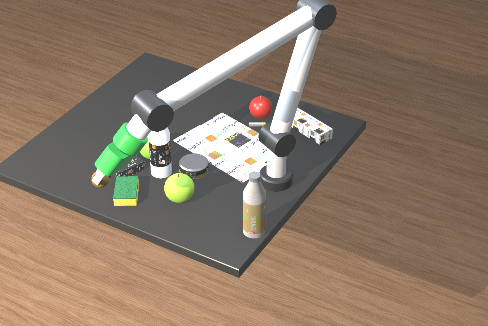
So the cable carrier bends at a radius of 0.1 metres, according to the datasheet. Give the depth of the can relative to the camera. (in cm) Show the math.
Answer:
Physical size ~ 8.4 cm
Edges: (178, 166), (208, 166)
Size in pixels = 208 - 178 = 30 px
Focal length ~ 980 px
Distance from the camera = focal length * physical size / size in pixels = 980 * 8.4 / 30 = 274.4 cm
